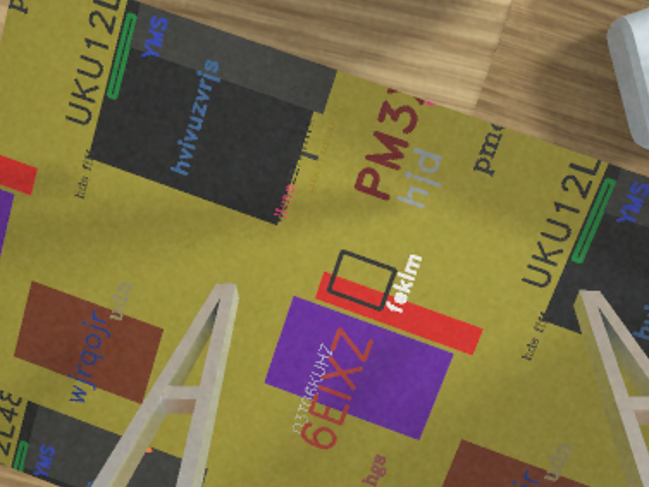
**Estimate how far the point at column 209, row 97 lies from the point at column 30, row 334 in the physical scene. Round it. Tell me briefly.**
4 inches

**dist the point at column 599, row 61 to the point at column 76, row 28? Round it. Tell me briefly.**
Somewhere around 6 inches.

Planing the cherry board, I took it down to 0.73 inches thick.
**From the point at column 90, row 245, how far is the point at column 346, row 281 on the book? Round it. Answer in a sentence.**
The distance is about 3 inches.

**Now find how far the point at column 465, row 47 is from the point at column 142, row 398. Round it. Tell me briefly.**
6 inches or so.

